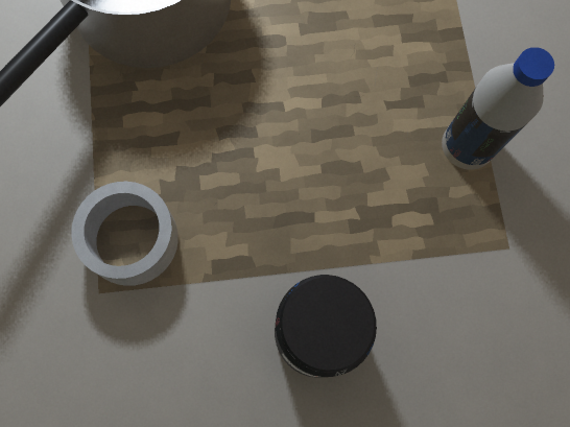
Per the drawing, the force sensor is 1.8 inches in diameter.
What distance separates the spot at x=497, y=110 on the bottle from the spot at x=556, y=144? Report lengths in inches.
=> Roughly 7.2 inches in a straight line.
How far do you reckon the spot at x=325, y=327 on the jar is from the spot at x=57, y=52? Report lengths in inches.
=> Just about 18.1 inches.
